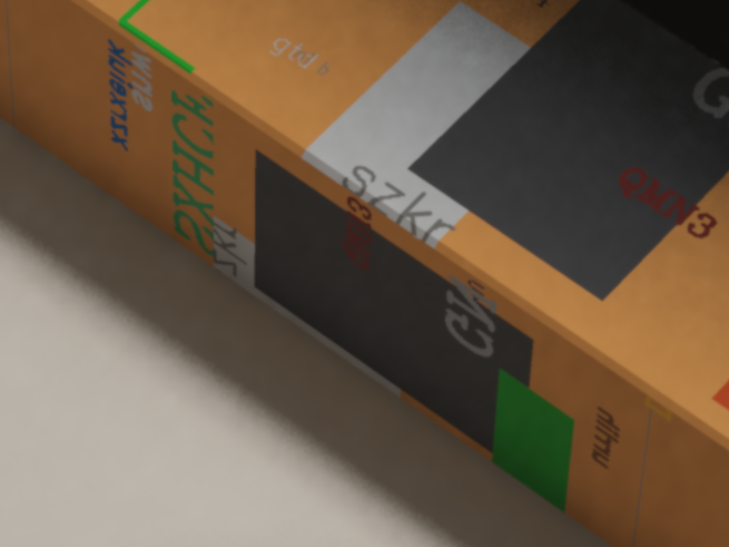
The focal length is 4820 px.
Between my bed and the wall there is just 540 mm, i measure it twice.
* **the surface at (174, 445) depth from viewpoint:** 582 mm
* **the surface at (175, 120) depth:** 578 mm
